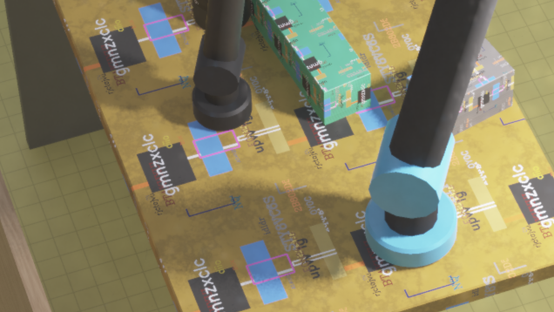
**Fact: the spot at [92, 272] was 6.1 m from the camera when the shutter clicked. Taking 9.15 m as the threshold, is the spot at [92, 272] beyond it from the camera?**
nope

